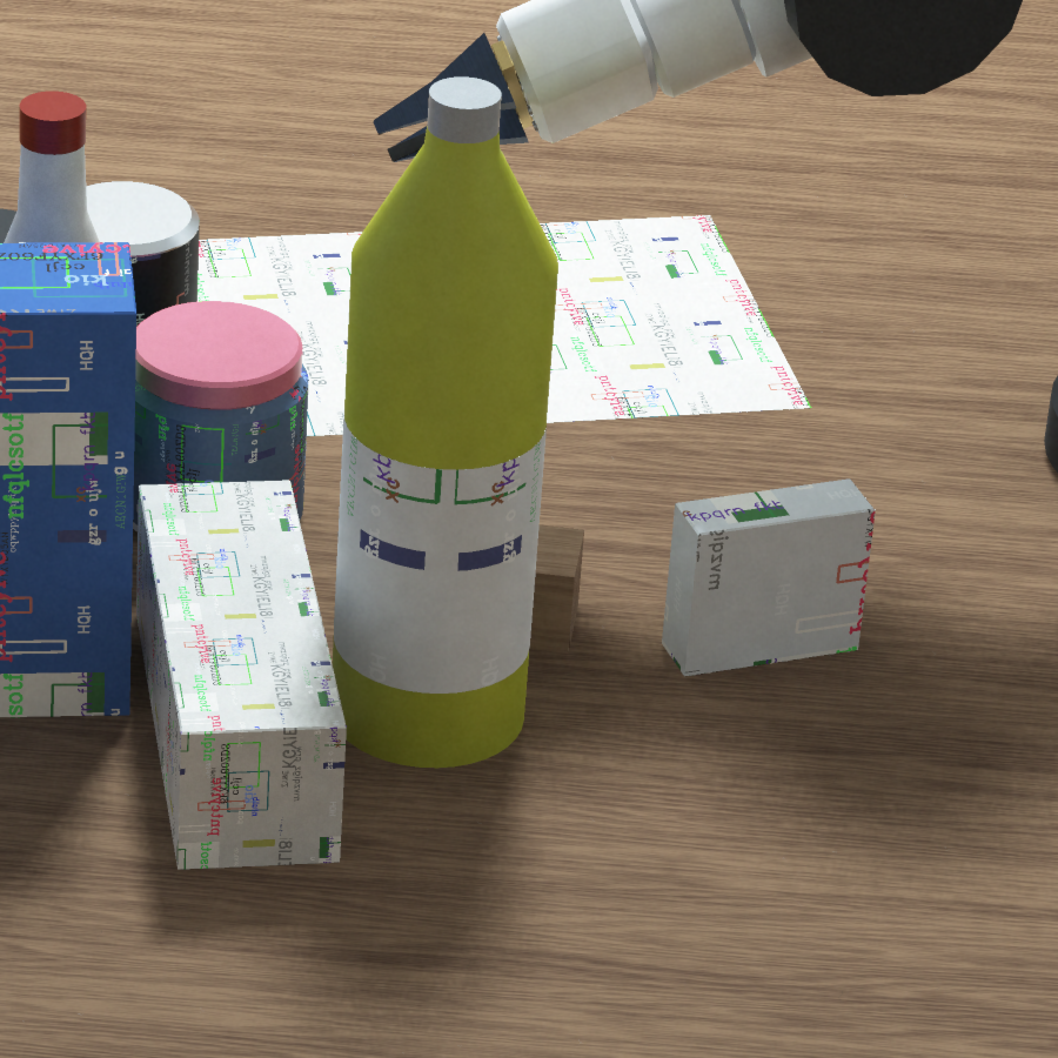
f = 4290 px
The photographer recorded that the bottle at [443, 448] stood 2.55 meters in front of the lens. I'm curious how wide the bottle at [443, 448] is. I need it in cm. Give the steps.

Depth ≈ 255.0 cm, as given
Edges: (343, 415), (546, 429)
Span in pixels = √((546 - 343)² + (429 - 415)²) = 203 px
Actual span = depth · span in pixels / focal length = 255.0 · 203 / 4290 = 12.1 cm
